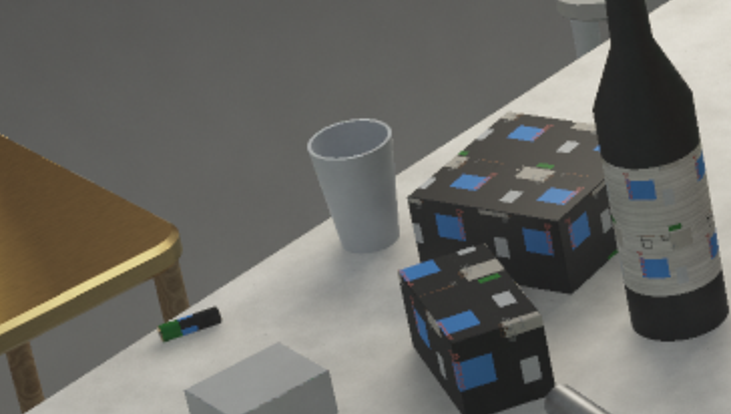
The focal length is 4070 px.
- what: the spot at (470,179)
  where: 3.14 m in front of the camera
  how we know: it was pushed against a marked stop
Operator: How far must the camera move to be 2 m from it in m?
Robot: 1.14 m.
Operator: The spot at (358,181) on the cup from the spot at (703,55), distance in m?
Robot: About 0.39 m.
